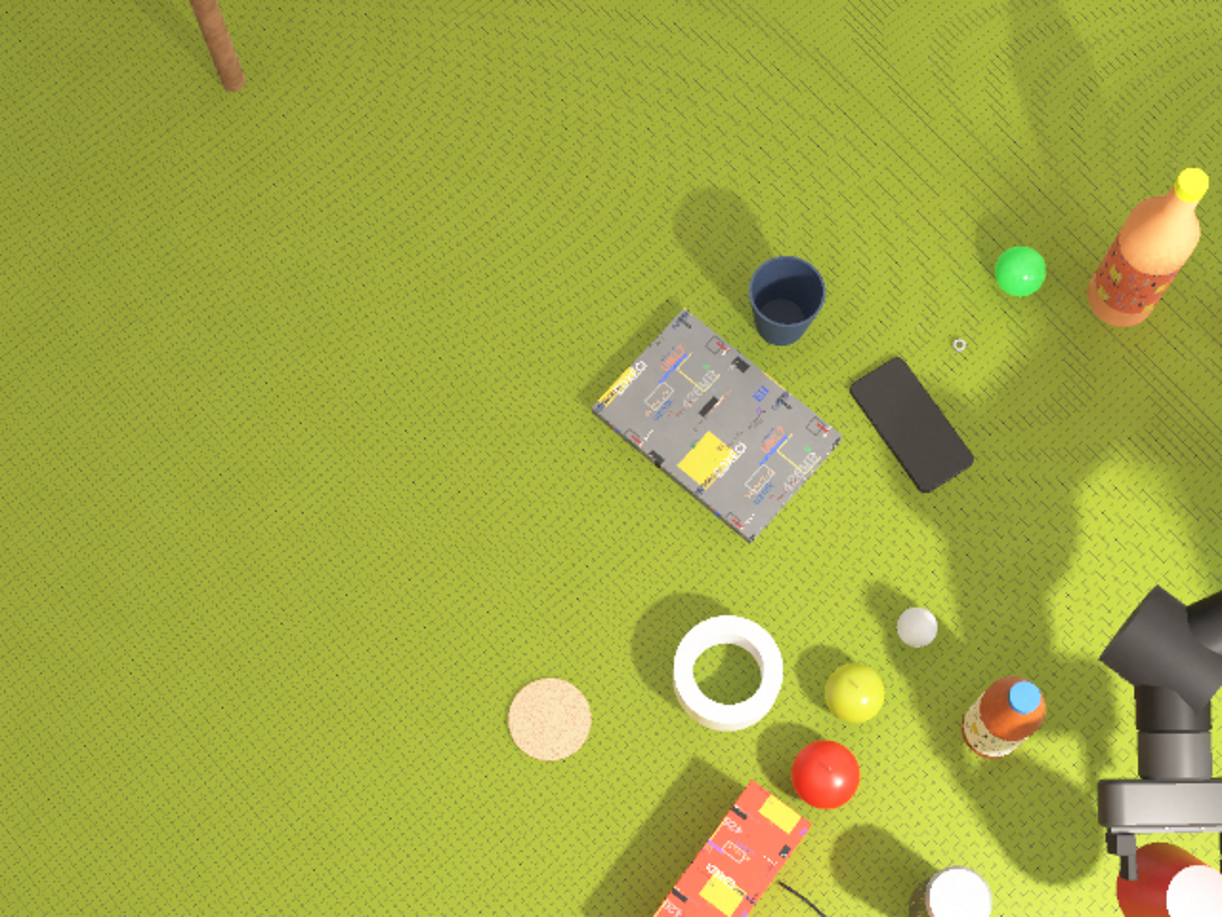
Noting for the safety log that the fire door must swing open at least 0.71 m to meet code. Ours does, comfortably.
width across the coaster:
0.08 m
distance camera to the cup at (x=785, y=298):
2.27 m
